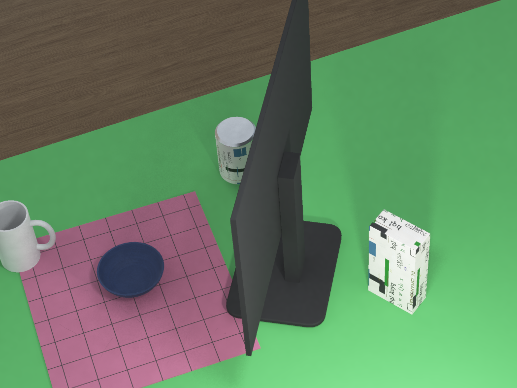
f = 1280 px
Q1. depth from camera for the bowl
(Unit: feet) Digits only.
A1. 7.3

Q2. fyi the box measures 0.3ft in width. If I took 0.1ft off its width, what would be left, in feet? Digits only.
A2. 0.2

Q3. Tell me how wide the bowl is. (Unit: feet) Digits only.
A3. 0.3

